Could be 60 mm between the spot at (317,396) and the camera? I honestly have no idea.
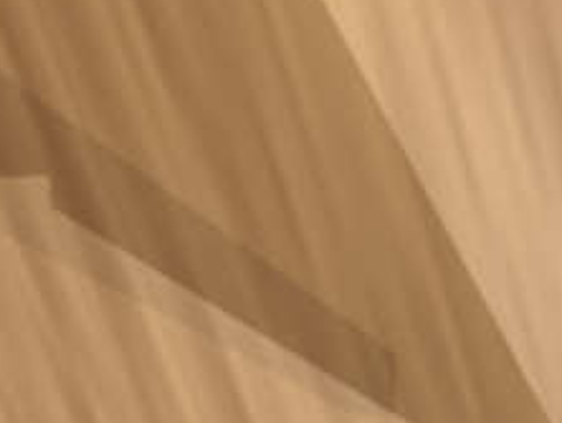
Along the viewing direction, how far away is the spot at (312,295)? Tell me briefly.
Close to 117 mm.
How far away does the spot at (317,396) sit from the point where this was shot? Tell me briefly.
122 mm.
